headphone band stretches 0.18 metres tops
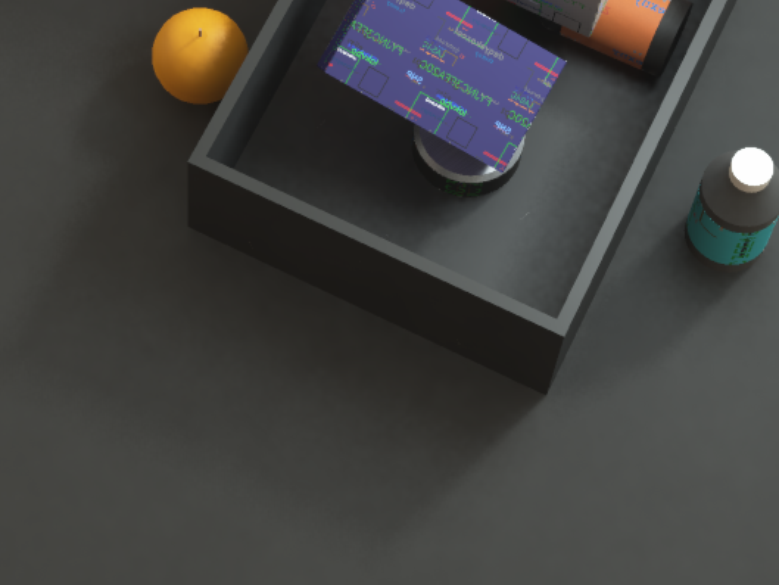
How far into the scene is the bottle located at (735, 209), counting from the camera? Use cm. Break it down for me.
Actual span ≈ 5.9 cm
Edge pixels: (697, 193), (773, 224)
Span in pixels = √((773 - 697)² + (224 - 193)²) = 82 px
Focal length ≈ 2950 px
Depth = focal length · actual span / span in pixels = 2950 · 5.9 / 82 = 212.3 cm
